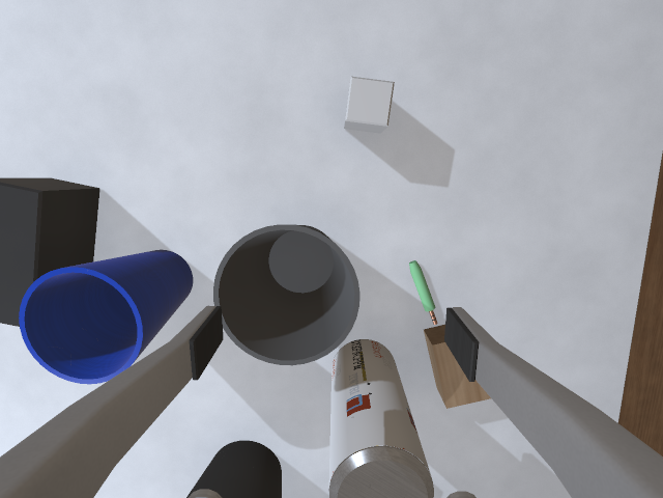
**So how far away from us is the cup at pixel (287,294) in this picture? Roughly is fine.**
30cm

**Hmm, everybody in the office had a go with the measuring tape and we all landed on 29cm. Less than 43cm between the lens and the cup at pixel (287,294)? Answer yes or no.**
yes

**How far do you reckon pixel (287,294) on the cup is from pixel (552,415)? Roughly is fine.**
22cm

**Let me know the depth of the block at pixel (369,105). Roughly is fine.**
23cm

